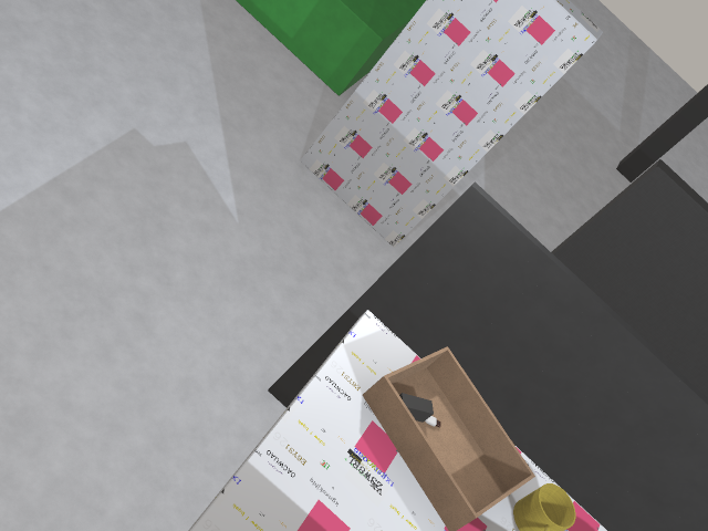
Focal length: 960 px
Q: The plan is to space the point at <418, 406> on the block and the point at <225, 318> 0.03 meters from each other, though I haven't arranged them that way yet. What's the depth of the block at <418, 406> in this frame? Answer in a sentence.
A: I'd estimate 1.82 meters.
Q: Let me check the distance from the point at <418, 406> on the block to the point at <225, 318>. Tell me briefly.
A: Approximately 1.03 meters.
